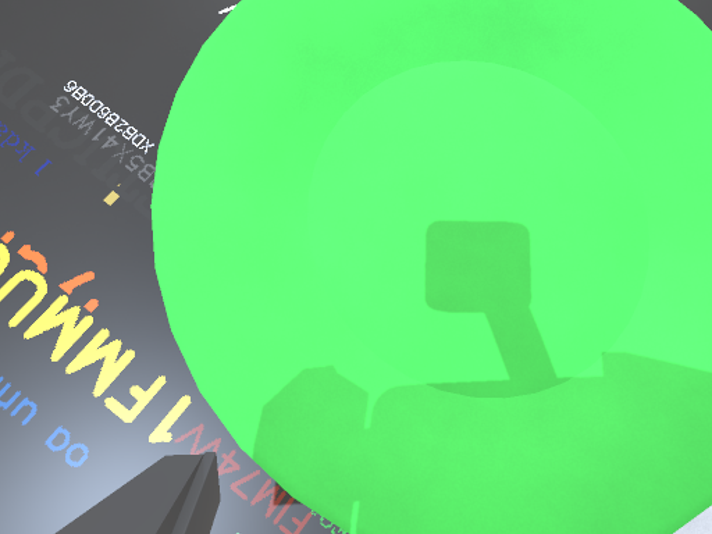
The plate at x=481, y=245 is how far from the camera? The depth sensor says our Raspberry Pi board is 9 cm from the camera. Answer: 20 cm
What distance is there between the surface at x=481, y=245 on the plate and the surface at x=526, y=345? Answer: 4 cm
